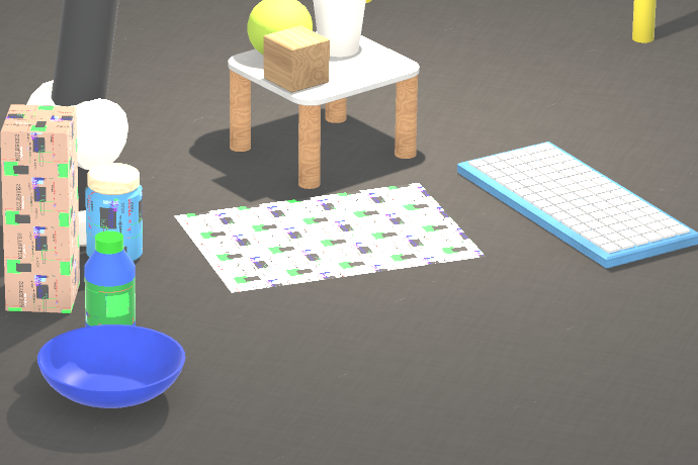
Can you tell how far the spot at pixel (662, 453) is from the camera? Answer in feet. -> The camera is 12 ft from the spot at pixel (662, 453).
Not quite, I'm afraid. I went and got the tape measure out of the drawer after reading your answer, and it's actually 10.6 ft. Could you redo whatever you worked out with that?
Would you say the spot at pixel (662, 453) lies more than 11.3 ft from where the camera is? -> No
